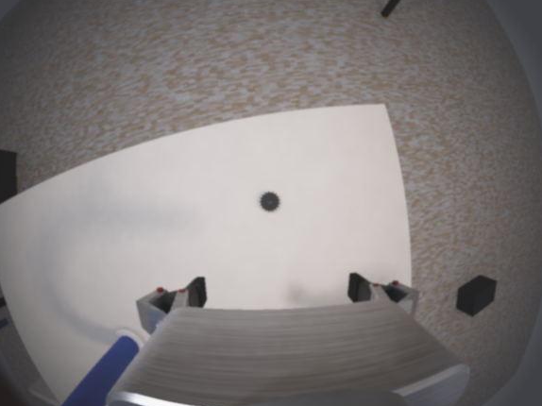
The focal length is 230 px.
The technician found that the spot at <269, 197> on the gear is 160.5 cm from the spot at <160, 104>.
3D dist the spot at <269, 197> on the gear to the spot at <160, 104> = 160.5 cm
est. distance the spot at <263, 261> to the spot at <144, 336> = 46.6 cm
